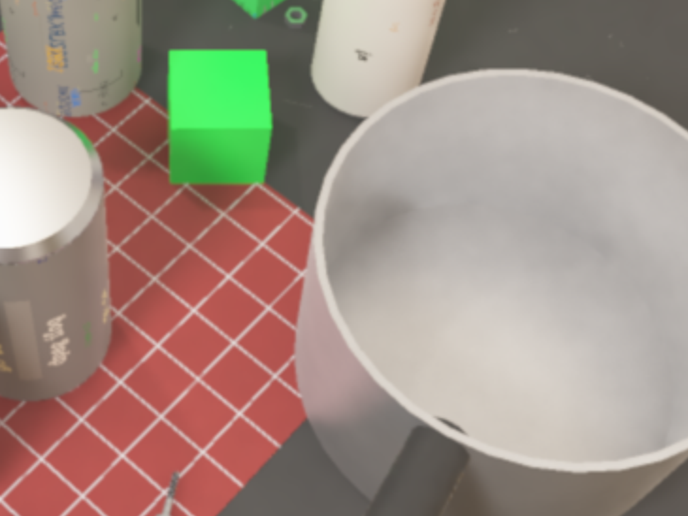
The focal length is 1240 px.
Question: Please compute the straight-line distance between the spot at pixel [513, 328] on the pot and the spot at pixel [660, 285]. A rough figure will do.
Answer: 6 cm

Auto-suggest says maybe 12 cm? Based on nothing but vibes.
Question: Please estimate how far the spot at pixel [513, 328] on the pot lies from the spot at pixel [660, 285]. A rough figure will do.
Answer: 6 cm

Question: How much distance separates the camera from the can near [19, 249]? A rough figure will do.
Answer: 41 cm

